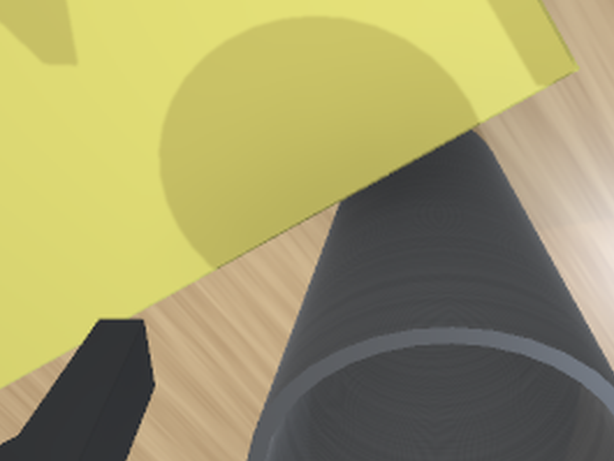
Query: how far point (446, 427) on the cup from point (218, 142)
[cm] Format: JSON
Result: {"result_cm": 8.5}
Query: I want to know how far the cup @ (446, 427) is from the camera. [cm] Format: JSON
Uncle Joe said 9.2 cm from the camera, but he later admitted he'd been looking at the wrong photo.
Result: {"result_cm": 16.3}
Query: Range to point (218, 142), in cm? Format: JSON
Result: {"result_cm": 14}
